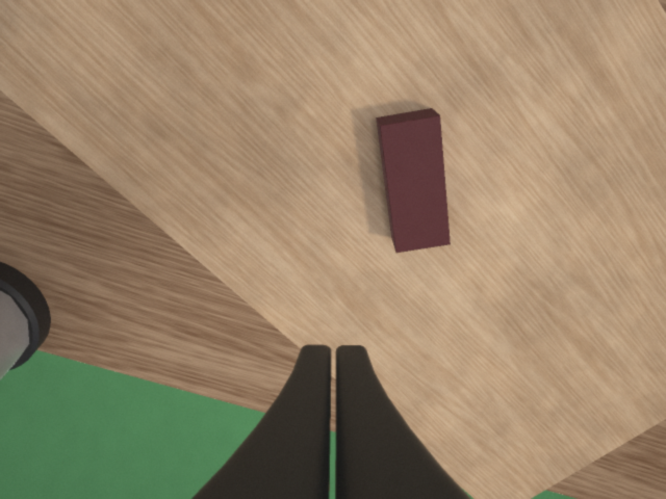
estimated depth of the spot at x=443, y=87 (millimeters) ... 332
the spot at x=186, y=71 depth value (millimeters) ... 325
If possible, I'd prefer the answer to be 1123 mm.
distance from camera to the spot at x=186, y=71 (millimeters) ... 325
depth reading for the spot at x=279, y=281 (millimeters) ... 388
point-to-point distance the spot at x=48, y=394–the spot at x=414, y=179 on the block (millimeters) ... 1477
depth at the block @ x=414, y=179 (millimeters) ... 329
